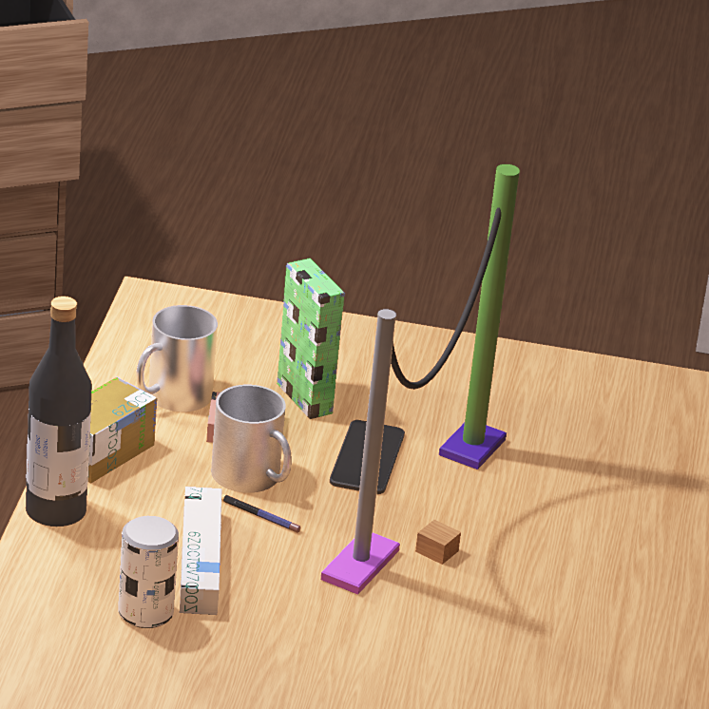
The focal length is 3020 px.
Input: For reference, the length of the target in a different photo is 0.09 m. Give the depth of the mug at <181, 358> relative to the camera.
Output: The depth is 3.91 m.
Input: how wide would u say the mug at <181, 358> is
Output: The mug at <181, 358>: about 0.1 m.
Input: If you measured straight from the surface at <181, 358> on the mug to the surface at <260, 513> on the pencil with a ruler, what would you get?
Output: I get 0.26 m.
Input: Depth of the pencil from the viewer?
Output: The camera is 3.76 m from the pencil.
